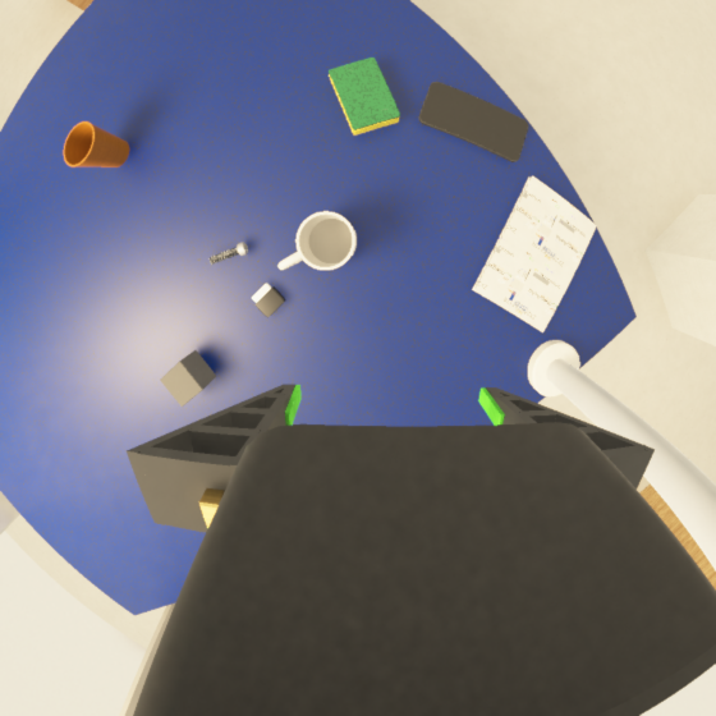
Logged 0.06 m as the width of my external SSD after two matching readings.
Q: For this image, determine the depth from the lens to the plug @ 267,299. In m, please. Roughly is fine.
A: 0.47 m
